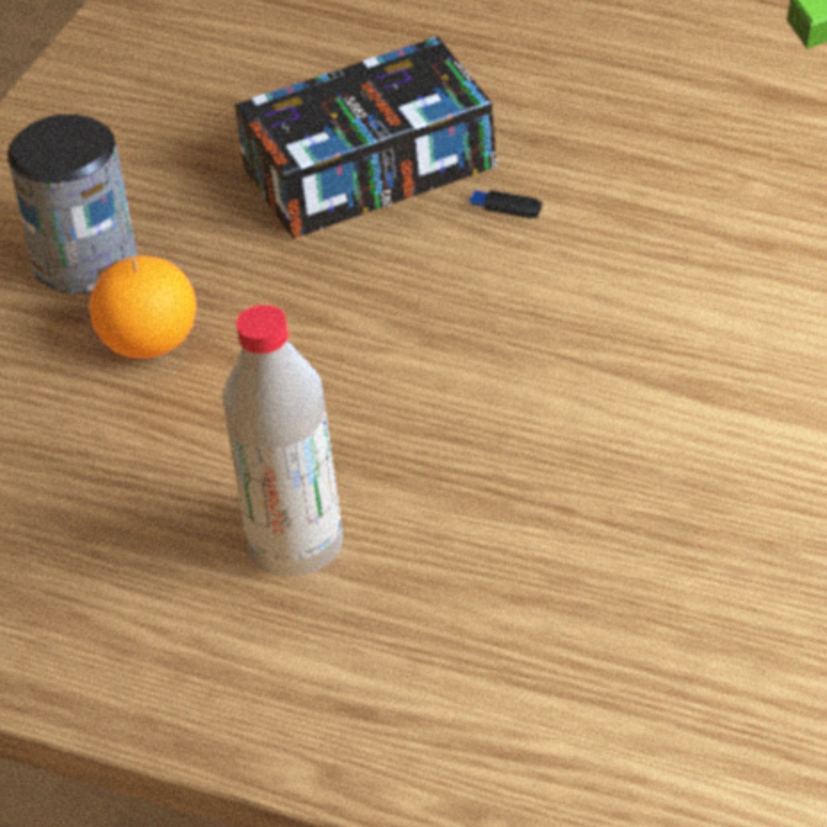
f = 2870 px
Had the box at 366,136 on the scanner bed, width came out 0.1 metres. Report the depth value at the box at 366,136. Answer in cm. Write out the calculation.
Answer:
Real size ~ 10.0 cm, as given
Opposite edges: (345, 68), (390, 204)
Size in pixels = sqrt((390 - 345)**2 + (204 - 68)**2) = 143 px
Depth = focal length * real size / size in pixels = 2870 * 10.0 / 143 = 200.7 cm
